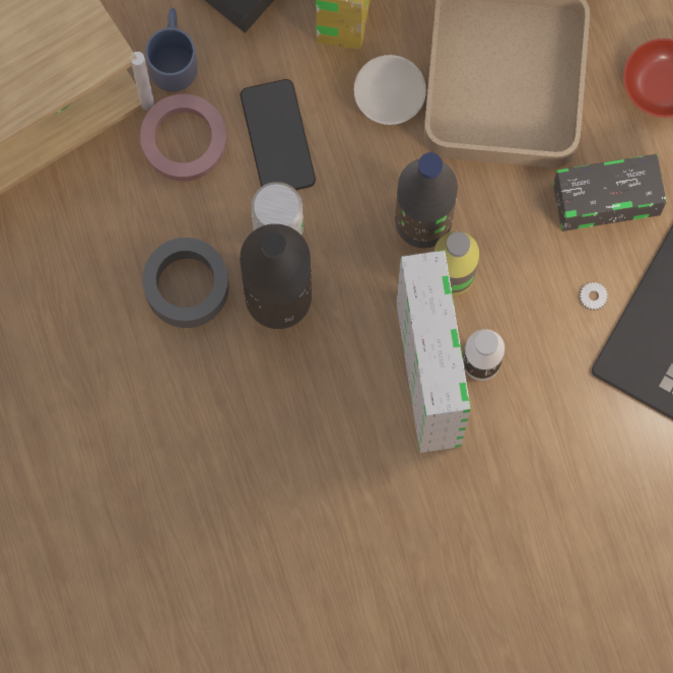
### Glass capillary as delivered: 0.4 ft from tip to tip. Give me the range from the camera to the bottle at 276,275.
12.6 ft, roughly.

